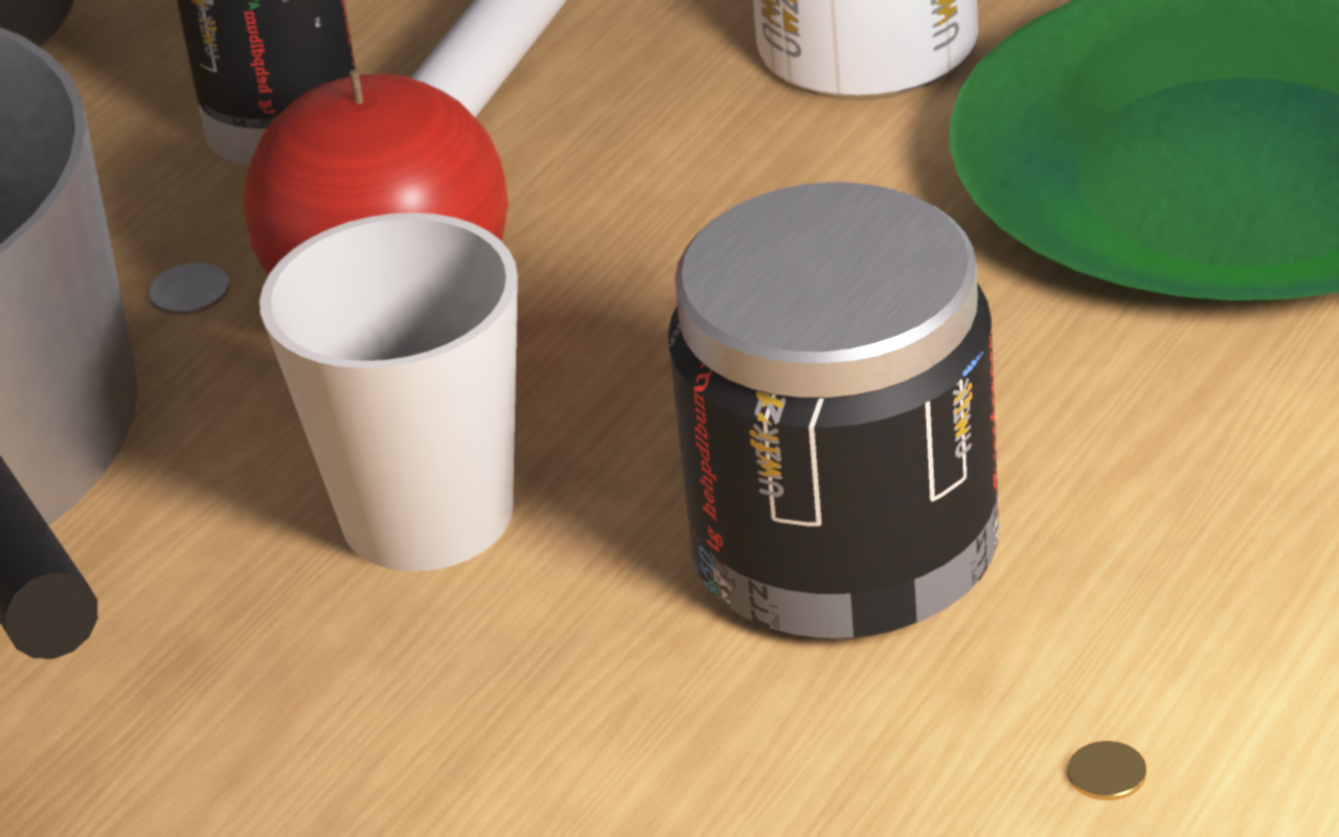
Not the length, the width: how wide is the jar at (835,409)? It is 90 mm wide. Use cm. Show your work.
Real size = 9.0 cm (your figure)
So the width is 9.0 cm.
